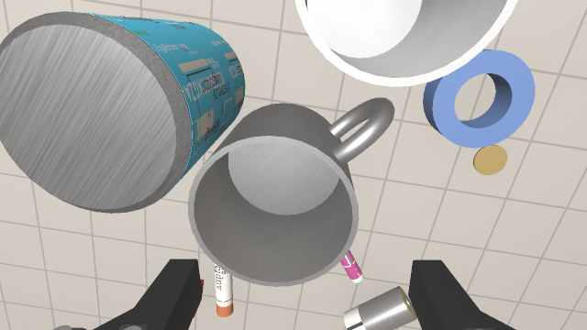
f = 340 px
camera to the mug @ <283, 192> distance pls approximately 24.1 centimetres
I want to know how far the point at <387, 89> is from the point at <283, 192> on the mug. approximately 9.9 centimetres
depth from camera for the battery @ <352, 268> approximately 25.4 centimetres
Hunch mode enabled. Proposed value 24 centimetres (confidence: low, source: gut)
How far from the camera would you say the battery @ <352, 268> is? approximately 25.4 centimetres
